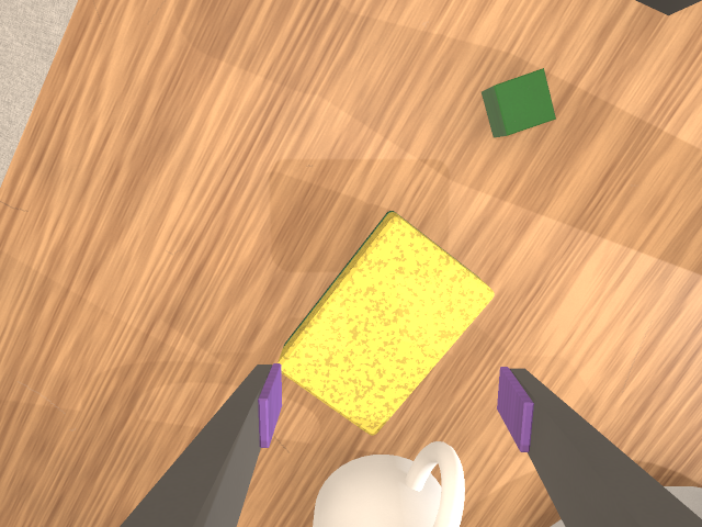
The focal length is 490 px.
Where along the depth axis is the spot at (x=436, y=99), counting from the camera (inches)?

9.3

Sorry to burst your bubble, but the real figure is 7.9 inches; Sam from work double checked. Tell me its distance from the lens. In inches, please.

7.9

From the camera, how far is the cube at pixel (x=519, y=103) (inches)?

7.2

